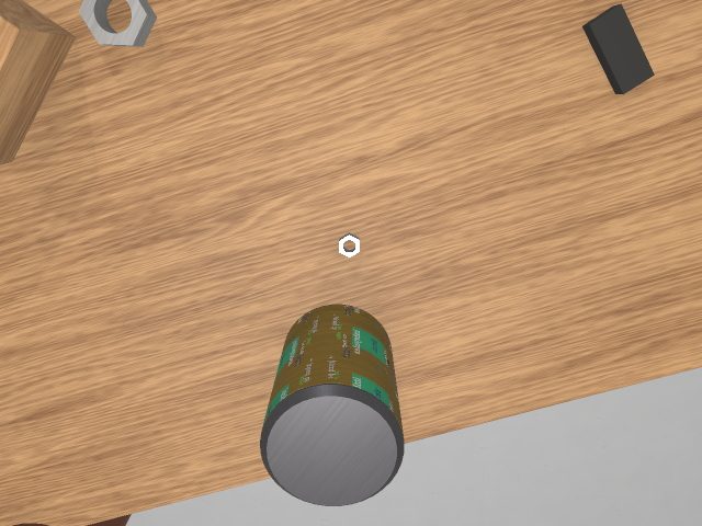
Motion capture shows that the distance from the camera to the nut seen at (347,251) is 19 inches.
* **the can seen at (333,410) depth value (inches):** 15
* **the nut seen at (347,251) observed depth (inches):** 19
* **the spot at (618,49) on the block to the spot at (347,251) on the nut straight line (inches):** 10
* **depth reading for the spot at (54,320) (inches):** 20
